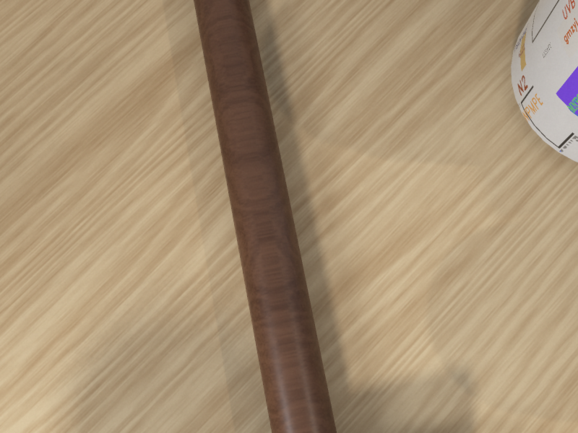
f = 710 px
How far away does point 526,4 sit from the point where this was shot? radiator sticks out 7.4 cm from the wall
33.6 cm
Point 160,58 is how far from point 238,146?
7.2 cm
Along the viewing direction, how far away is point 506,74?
32.7 cm
